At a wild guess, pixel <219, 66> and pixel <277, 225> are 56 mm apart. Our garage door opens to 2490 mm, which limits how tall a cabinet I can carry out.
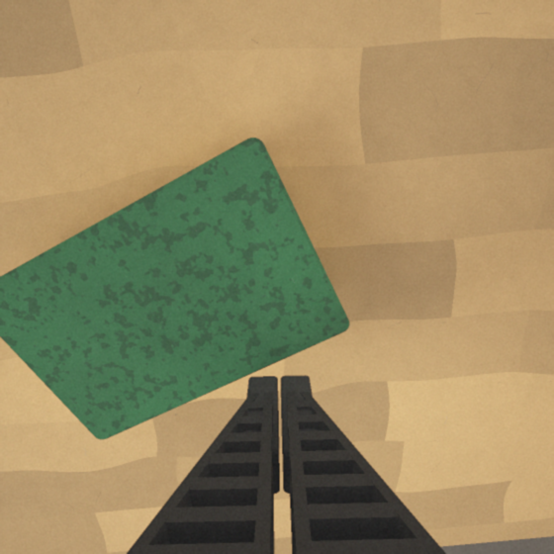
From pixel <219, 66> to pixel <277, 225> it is 58 mm.
